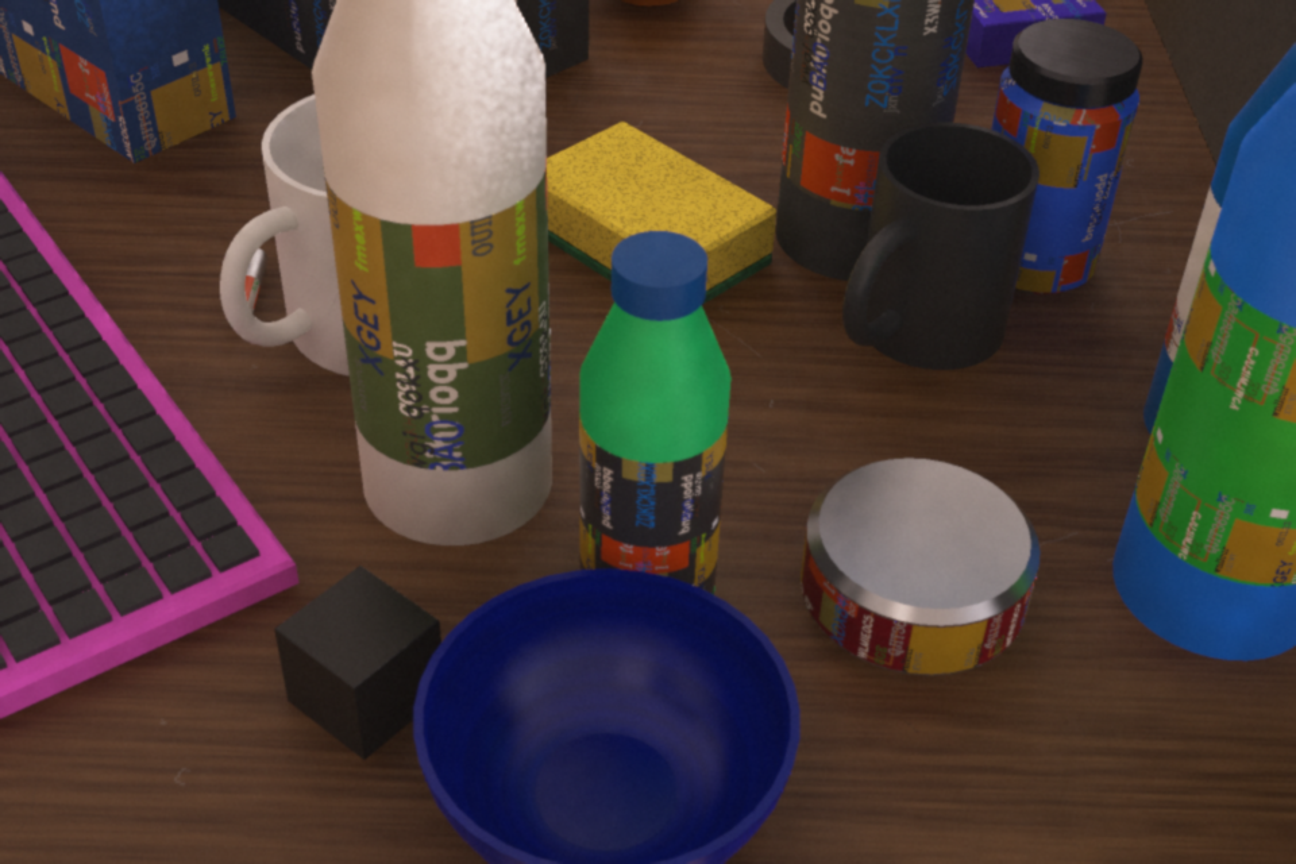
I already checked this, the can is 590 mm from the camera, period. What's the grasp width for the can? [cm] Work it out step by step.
Distance ≈ 59.0 cm (your figure)
Endpoints: (804, 538), (1030, 594)
Size in the image = sqrt((1030 - 804)^2 + (594 - 538)^2) = 233 px
Focal length ≈ 1660 px
Physical size = distance * size in the image / focal length = 59.0 * 233 / 1660 = 8.3 cm
